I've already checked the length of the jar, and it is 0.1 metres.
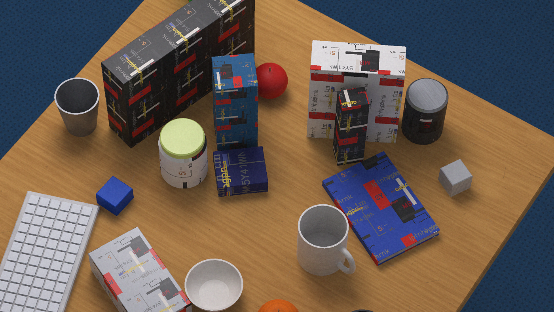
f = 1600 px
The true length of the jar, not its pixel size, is 0.1 metres.
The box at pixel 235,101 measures 0.06 metres across.
